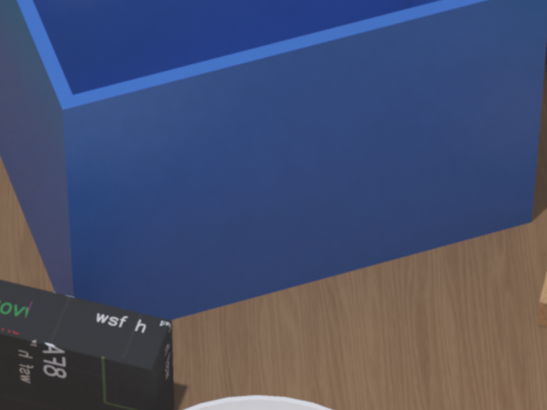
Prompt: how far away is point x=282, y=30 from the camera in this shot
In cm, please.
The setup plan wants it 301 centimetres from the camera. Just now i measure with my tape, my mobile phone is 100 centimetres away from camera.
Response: 258

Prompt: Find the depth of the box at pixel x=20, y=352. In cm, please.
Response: 234

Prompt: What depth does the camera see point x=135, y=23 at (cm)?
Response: 252

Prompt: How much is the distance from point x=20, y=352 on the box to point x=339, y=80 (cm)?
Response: 25

